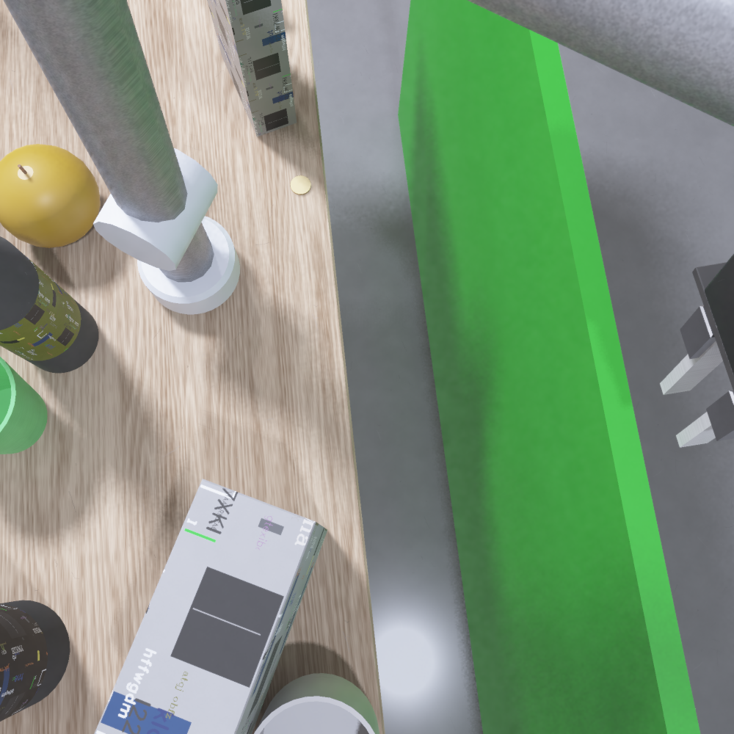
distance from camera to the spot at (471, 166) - 788 millimeters
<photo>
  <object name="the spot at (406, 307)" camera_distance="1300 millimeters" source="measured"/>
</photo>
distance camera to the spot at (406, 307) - 1300 millimeters
